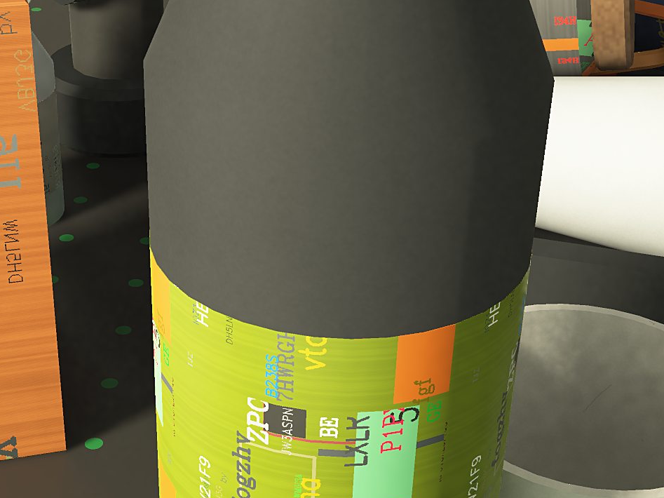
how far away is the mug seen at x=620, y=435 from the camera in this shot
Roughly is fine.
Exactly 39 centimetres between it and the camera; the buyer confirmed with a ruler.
39 centimetres
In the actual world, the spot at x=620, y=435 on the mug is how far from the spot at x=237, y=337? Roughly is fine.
19 centimetres
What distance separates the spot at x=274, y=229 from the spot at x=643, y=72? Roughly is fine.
54 centimetres
